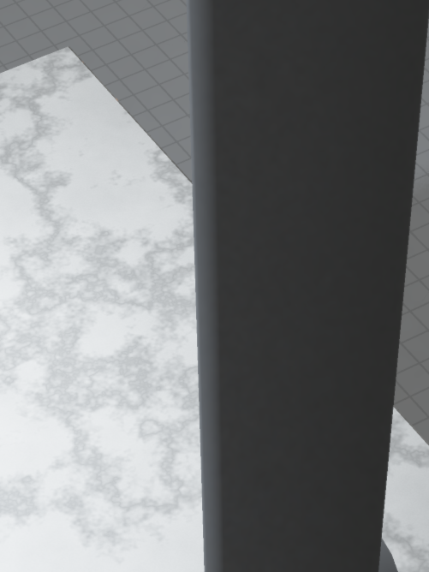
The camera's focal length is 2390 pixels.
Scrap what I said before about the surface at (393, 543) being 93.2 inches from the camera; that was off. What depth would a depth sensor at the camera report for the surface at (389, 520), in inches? 48.2 inches.
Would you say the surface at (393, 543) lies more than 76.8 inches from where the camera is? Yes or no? No.
